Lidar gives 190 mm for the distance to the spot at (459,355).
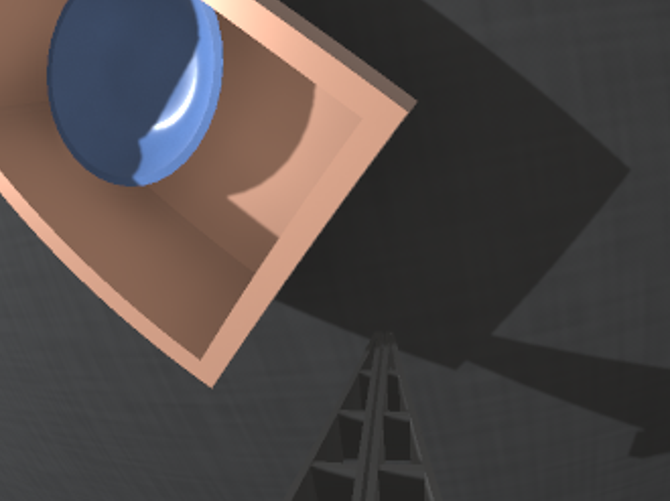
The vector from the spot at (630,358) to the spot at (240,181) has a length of 187 mm.
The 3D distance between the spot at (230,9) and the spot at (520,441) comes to 219 mm.
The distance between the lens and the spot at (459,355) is 190 mm.
